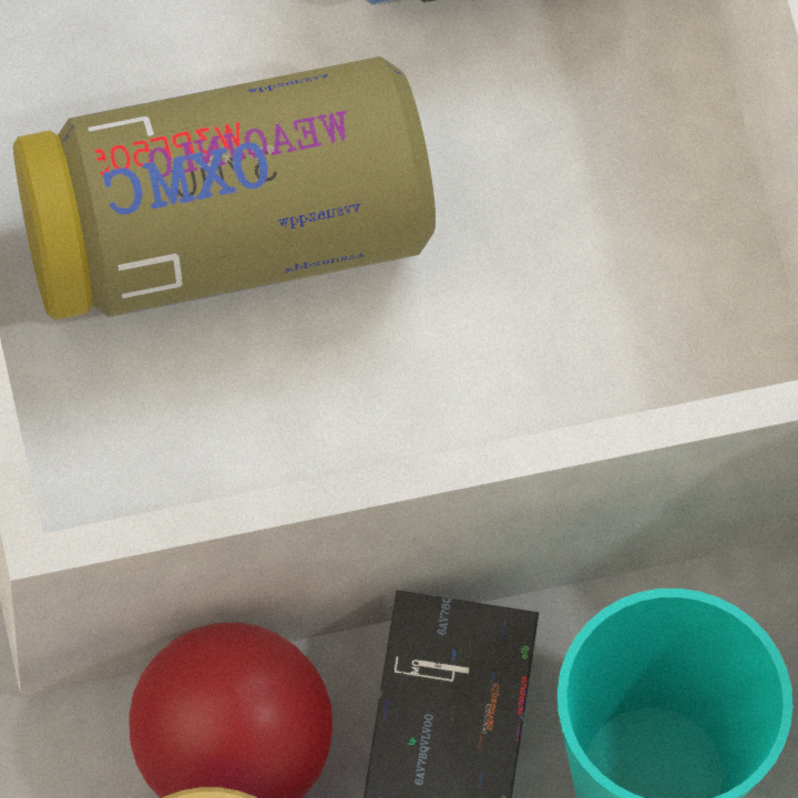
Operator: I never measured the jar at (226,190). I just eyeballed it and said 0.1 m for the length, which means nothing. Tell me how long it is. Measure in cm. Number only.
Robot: 14
